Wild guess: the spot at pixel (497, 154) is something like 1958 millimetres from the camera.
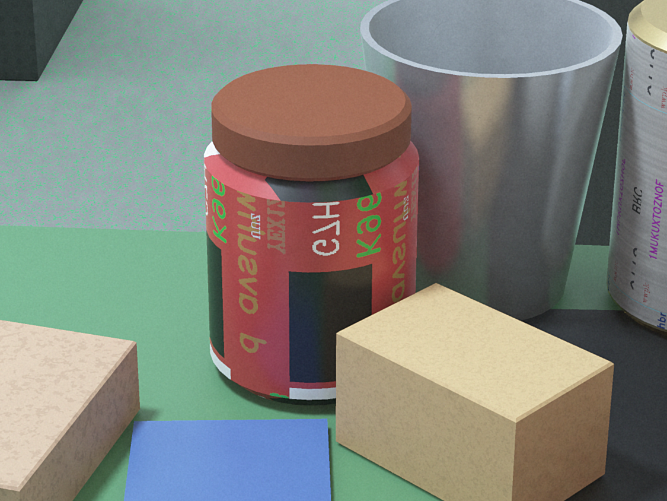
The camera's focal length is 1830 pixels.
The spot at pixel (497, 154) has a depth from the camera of 612 millimetres.
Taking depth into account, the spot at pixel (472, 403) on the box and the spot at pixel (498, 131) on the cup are 114 millimetres apart.
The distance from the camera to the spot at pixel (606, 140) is 2063 millimetres.
